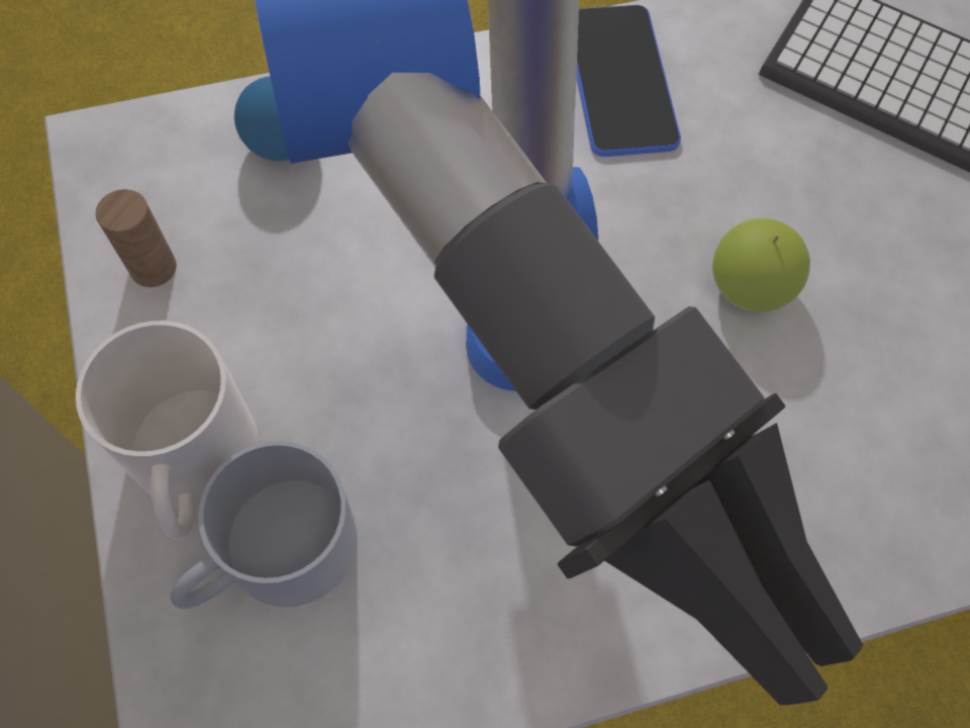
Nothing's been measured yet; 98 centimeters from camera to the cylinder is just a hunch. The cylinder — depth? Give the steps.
Real size: about 3.5 cm
Opposite edges: (115, 250), (158, 226)
Size in the image = sqrt((158 - 115)^2 + (250 - 226)^2) = 49 px
Focal length: about 960 px
Distance from the camera = focal length * real size / size in the image = 960 * 3.5 / 49 = 68.6 cm
